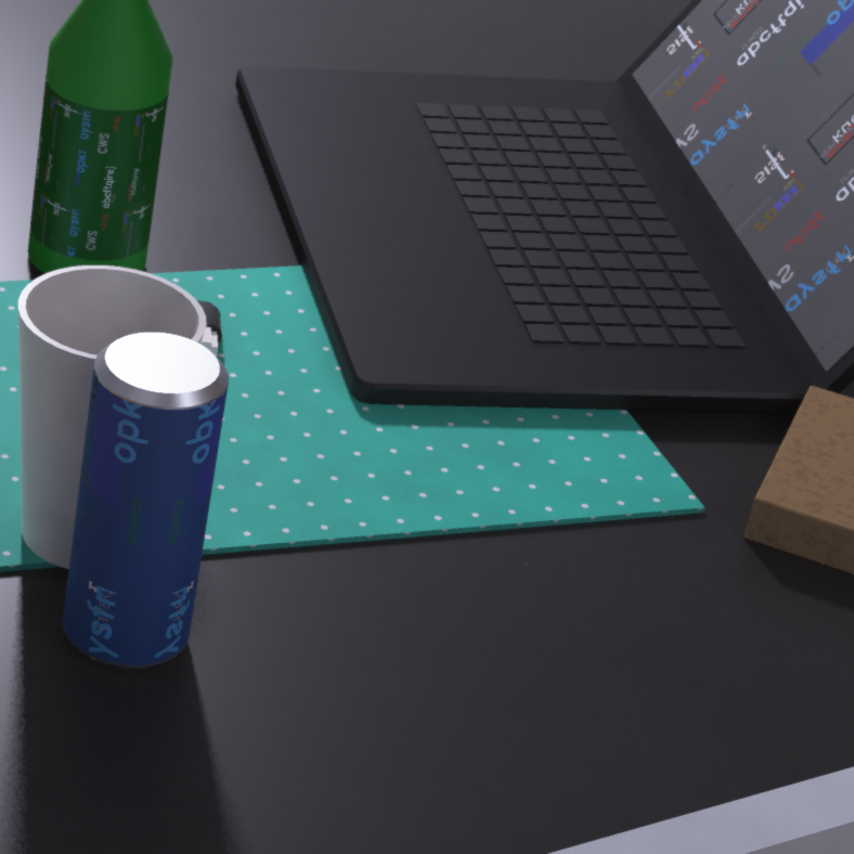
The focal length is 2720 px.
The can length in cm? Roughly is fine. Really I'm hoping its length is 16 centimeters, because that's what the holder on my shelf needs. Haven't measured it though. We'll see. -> approx. 14 centimeters
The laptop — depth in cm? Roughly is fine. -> approx. 146 centimeters
